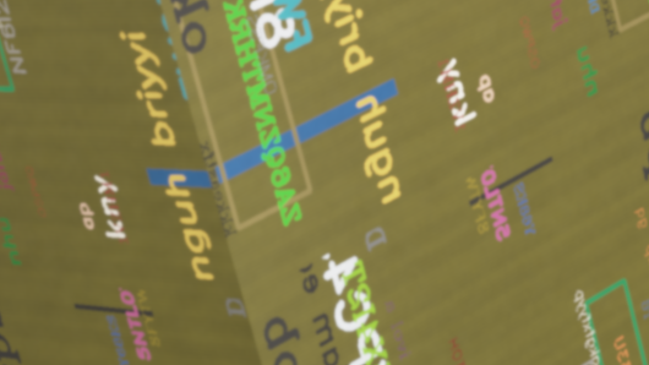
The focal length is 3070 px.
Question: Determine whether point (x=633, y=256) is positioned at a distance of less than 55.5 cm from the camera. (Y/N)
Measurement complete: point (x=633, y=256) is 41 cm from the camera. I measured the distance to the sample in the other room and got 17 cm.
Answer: Y

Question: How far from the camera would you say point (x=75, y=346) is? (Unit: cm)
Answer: 39.5

